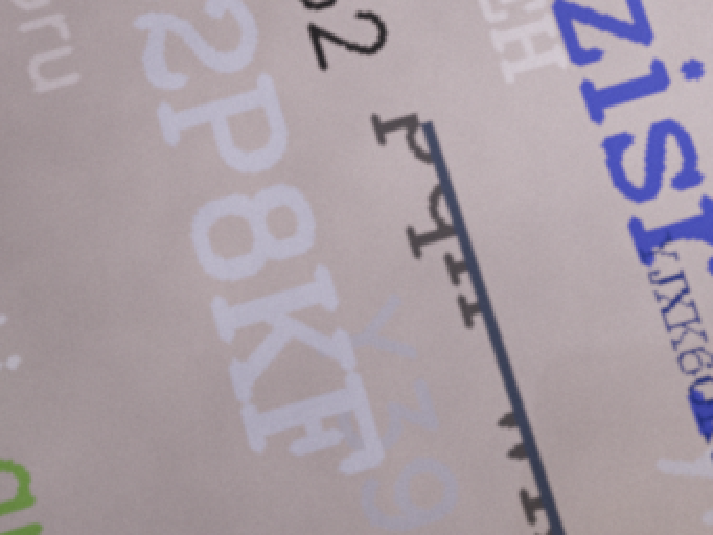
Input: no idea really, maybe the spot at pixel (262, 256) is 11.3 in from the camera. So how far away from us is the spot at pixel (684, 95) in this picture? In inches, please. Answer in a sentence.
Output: It's about 9 in away.
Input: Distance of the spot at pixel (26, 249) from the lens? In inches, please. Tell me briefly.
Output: Close to 9.1 in.
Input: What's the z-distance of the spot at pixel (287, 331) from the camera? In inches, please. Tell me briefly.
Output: 8.8 in or so.
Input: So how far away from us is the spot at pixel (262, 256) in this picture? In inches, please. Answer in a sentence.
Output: It's roughly 9 in from the lens.
